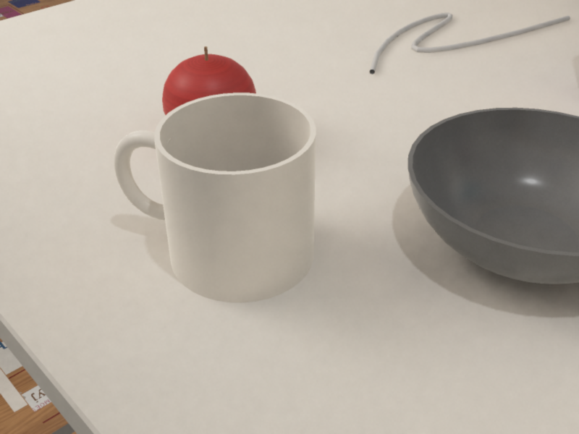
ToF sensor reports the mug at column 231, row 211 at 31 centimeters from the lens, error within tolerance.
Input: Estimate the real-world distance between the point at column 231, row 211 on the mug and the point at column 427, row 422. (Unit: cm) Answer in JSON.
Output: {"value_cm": 11.6}
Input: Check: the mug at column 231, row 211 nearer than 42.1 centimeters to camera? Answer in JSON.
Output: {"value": true}
